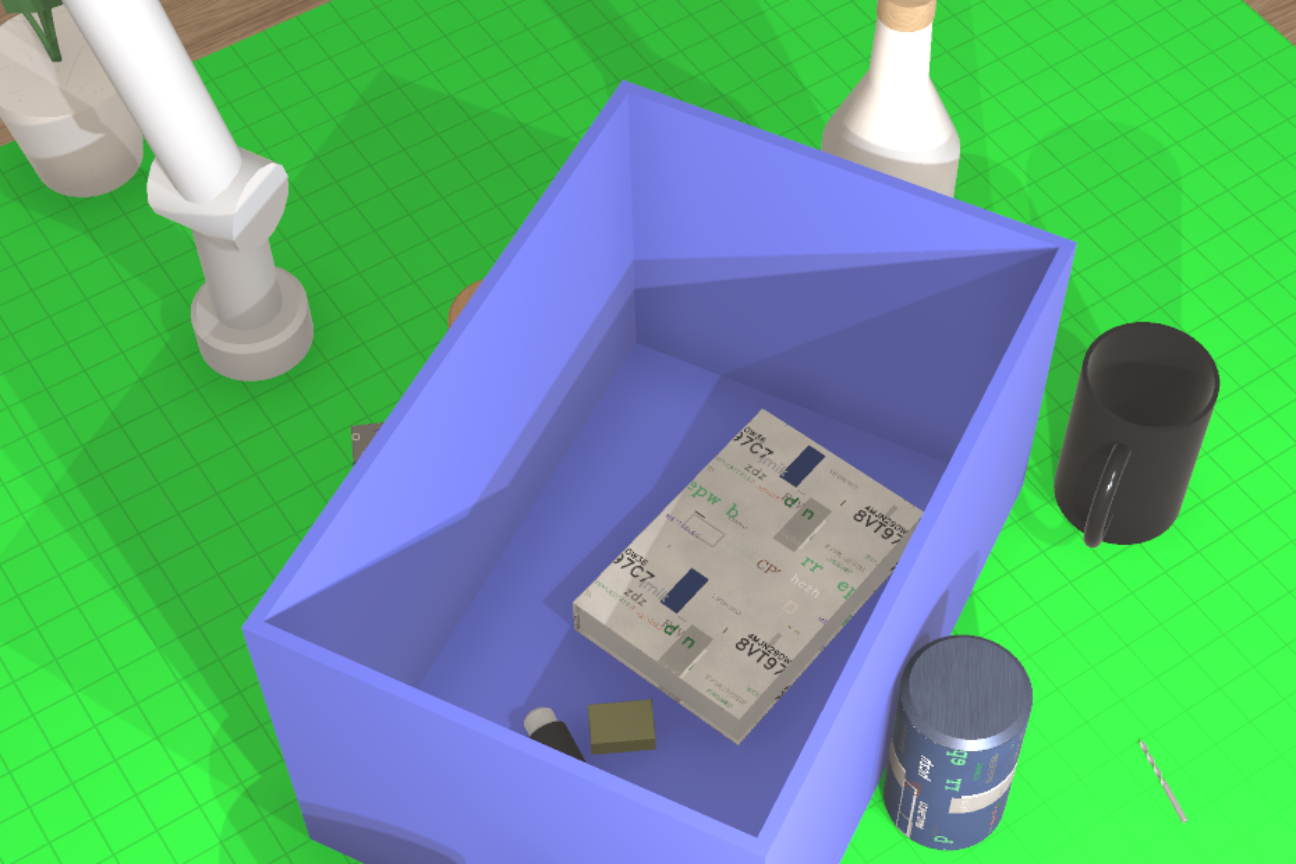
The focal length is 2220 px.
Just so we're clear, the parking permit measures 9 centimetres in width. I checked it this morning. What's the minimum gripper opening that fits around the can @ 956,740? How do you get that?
Depth ≈ 110.6 cm
Endpoints: (893, 727), (1018, 758)
Span in the image = sqrt((1018 - 893)^2 + (758 - 727)^2) = 129 px
Physical span = depth * span in the image / focal length = 110.6 * 129 / 2220 = 6.4 cm
